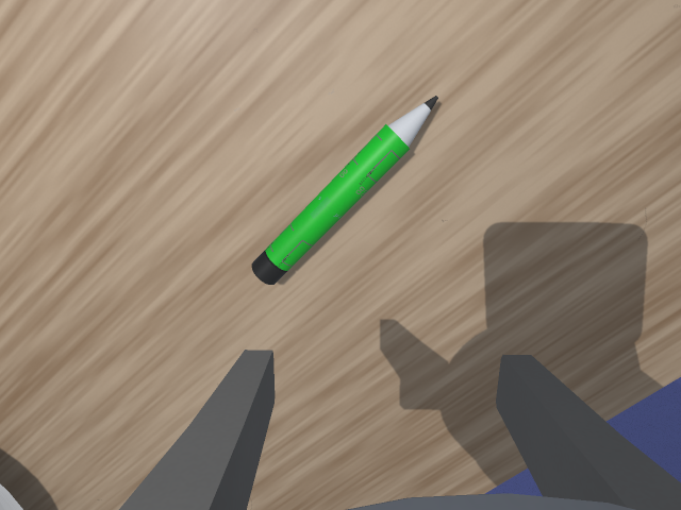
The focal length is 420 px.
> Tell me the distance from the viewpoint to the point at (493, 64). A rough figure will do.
The range from the camera to the point at (493, 64) is 18 cm.
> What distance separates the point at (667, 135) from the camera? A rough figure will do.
The point at (667, 135) sits 19 cm from the camera.
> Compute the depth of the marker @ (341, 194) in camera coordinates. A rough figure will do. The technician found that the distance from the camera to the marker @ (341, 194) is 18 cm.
The marker @ (341, 194) sits 18 cm from the camera.
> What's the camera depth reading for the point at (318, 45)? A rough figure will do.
The z-distance from the camera to the point at (318, 45) is 17 cm.
